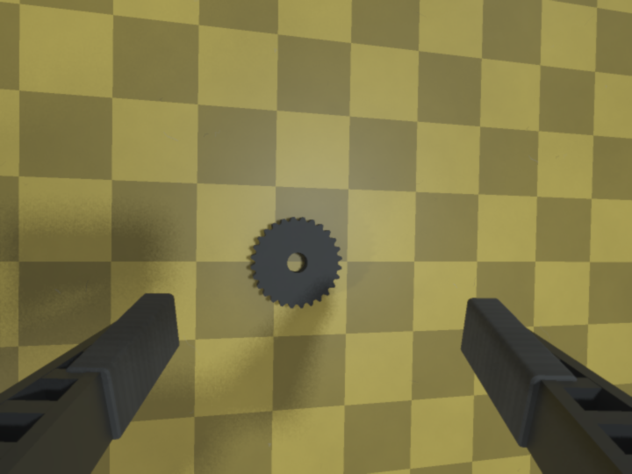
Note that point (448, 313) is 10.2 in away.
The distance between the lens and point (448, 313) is 10.2 in.
